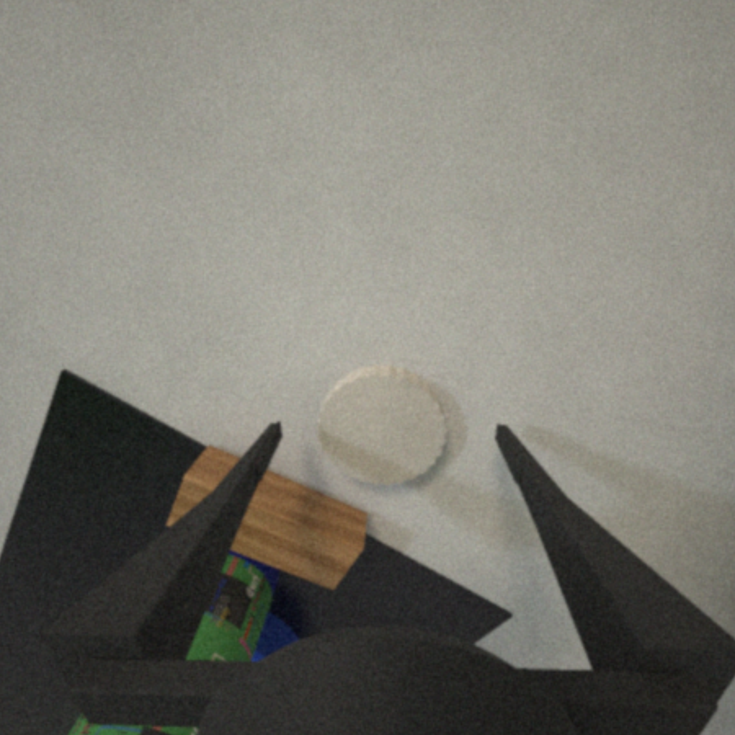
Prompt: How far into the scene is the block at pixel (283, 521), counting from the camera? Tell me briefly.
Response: Estimated at 6.8 in.

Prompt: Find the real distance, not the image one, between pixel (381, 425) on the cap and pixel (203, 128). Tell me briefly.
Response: Just about 5.1 in.

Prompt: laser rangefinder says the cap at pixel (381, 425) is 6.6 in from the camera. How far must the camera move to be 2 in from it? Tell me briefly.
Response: It works out to 4.6 in.

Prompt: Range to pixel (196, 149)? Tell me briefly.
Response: It's 5.7 in away.

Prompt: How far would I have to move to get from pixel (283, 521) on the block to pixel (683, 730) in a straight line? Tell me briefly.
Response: I get 5.8 in.

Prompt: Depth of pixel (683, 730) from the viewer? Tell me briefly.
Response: 2.5 in.

